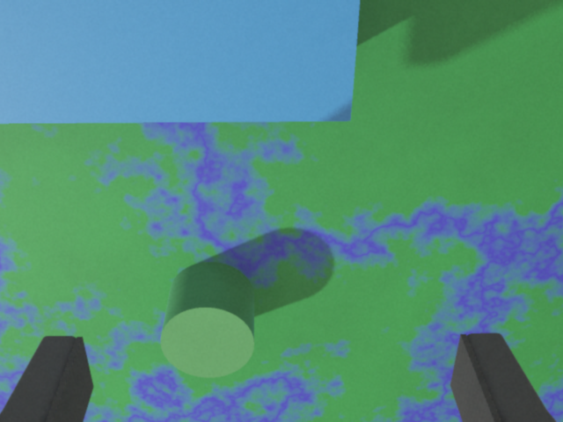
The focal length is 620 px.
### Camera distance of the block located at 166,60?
The block located at 166,60 sits 13.7 centimeters from the camera.

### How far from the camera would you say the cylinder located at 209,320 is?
The depth of the cylinder located at 209,320 is 20.3 centimeters.

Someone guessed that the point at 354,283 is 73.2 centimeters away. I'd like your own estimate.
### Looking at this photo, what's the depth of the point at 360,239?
The point at 360,239 is at a depth of 21.9 centimeters.

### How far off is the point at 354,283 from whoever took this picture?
The point at 354,283 sits 22.9 centimeters from the camera.

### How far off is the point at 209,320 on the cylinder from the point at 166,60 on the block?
The vector from the point at 166,60 on the block to the point at 209,320 on the cylinder has a length of 9.5 centimeters.

